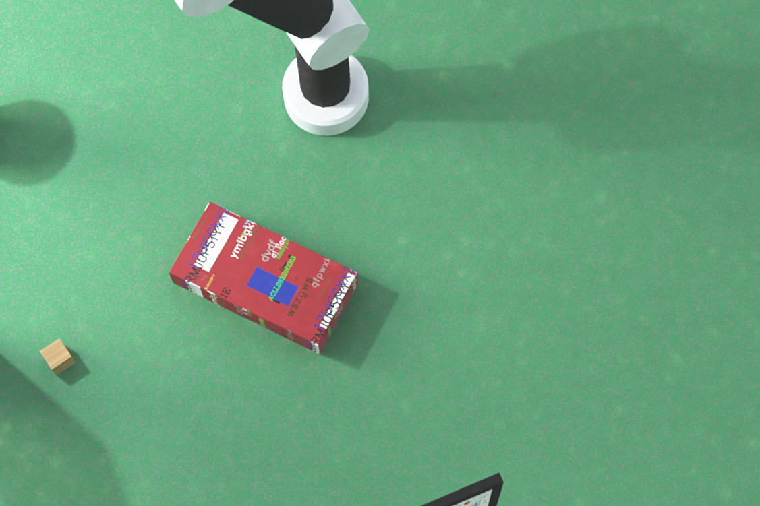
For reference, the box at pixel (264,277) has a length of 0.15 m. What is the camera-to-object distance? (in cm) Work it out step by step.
True span = 15.0 cm (from the question)
Edges: (187, 239), (341, 314)
Apparent span = sqrt((341 - 187)**2 + (314 - 239)**2) = 171 px
Focal length ~ 1740 px
Distance = focal length * true span / apparent span = 1740 * 15.0 / 171 = 152.6 cm
